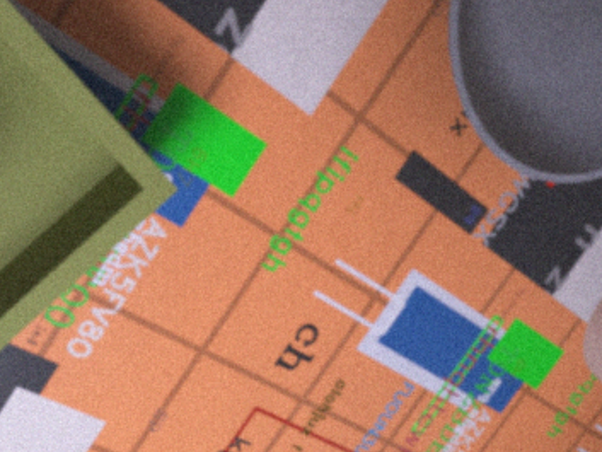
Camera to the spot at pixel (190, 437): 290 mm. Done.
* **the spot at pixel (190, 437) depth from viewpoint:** 290 mm
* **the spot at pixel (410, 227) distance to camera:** 304 mm
